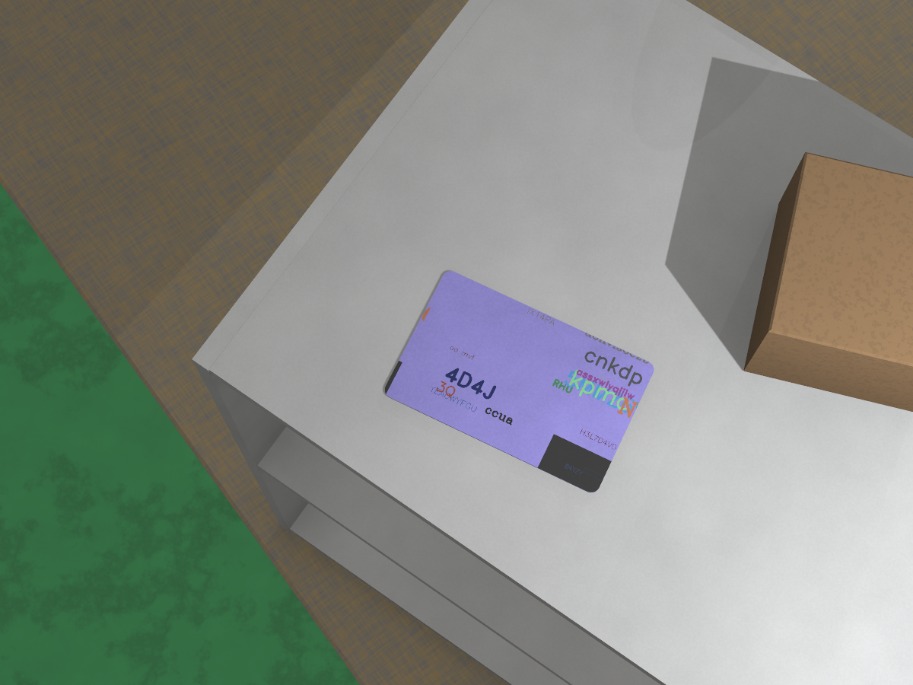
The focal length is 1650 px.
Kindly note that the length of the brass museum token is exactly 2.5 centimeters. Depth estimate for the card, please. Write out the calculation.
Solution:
True span: about 8.6 cm
Edge pixels: (414, 330), (625, 430)
Apparent span = sqrt((625 - 414)^2 + (430 - 330)^2) = 233 px
Depth = focal length * true span / apparent span = 1650 * 8.6 / 233 = 60.9 cm
